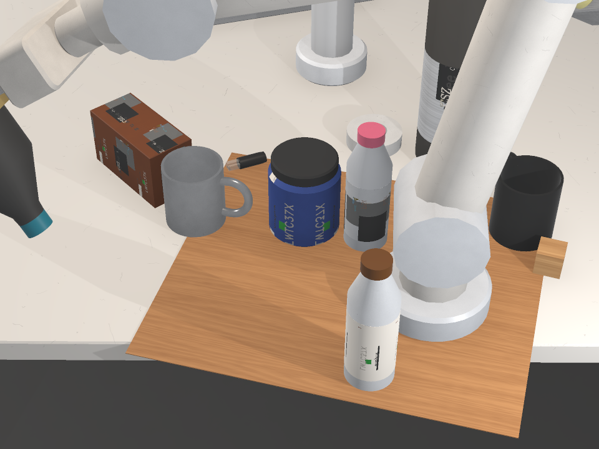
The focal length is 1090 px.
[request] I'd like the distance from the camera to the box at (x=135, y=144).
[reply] It's roughly 127.2 cm from the lens.
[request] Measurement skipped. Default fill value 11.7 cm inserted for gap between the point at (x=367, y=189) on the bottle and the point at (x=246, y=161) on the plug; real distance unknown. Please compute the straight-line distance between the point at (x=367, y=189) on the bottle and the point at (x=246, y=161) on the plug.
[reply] About 22.1 cm.
